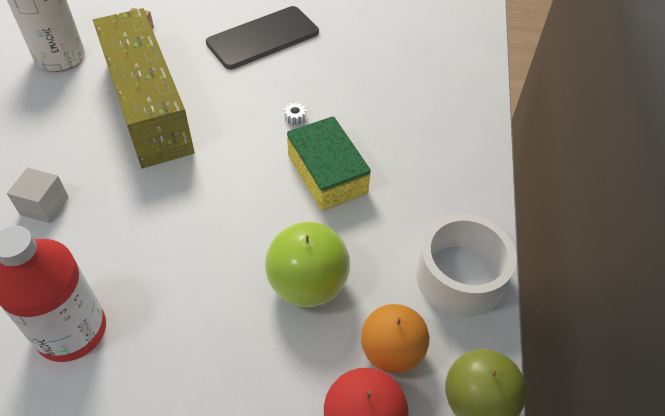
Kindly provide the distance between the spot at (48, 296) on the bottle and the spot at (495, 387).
~14.8 inches
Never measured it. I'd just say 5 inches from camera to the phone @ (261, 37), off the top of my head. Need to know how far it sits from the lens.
~34.8 inches
